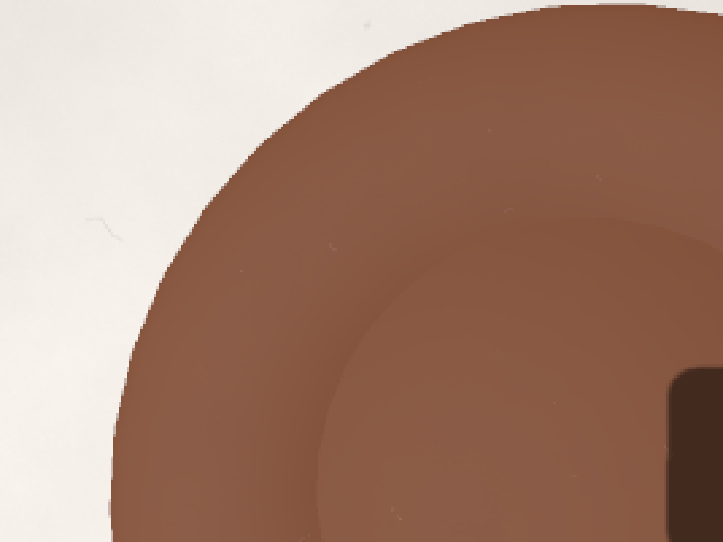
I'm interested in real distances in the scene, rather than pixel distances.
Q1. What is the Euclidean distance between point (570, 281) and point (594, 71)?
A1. 5 centimeters

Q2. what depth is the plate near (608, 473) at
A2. 21.6 centimeters

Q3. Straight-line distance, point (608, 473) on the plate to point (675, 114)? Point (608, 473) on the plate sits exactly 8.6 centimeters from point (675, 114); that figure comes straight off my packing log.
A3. 8.6 centimeters

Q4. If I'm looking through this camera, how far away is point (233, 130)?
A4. 26.2 centimeters

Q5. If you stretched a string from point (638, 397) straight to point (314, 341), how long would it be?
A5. 8 centimeters

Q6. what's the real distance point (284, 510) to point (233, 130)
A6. 10.1 centimeters

